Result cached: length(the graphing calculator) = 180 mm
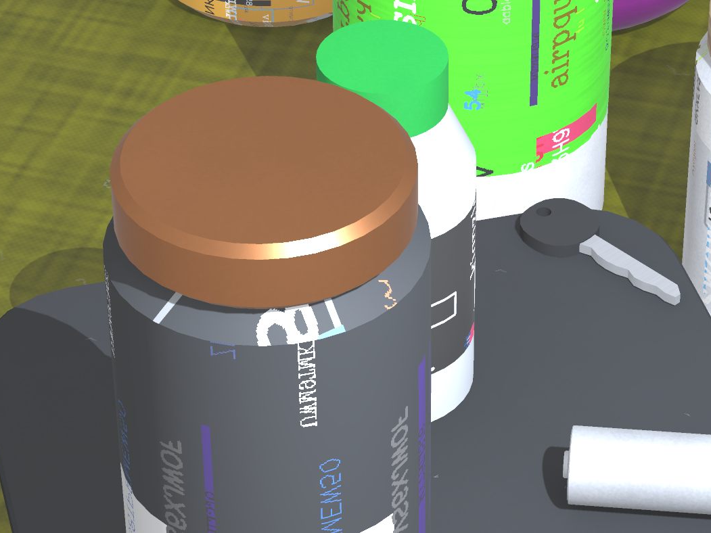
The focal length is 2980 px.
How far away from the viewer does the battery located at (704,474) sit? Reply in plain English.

Seen from the camera, the battery located at (704,474) lies at a depth of 677 mm.

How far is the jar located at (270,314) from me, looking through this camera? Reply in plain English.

The z-distance from the camera to the jar located at (270,314) is 545 mm.

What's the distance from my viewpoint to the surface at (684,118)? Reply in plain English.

The range from the camera to the surface at (684,118) is 1017 mm.

